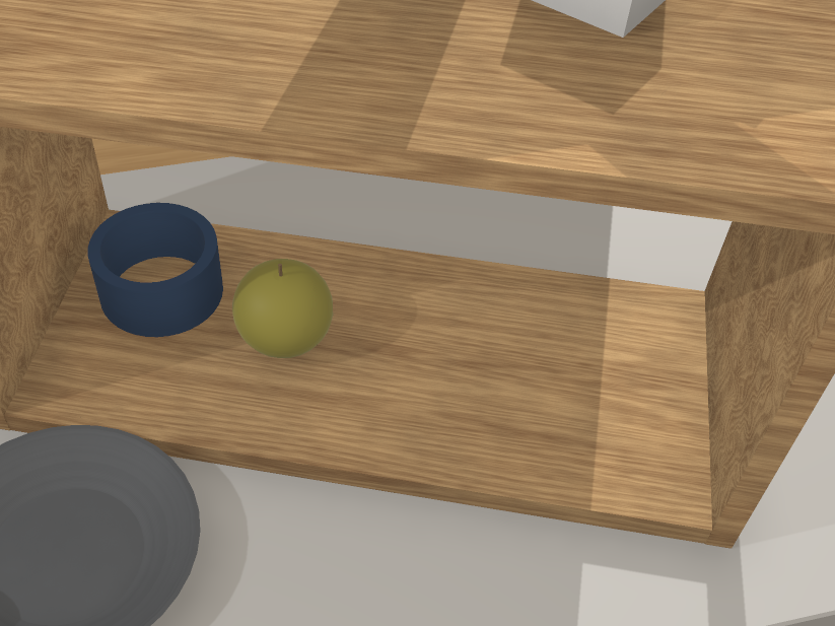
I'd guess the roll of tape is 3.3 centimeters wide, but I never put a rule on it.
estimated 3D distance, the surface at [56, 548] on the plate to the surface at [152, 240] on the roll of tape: 25.9 centimeters.
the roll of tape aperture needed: 9 centimeters.
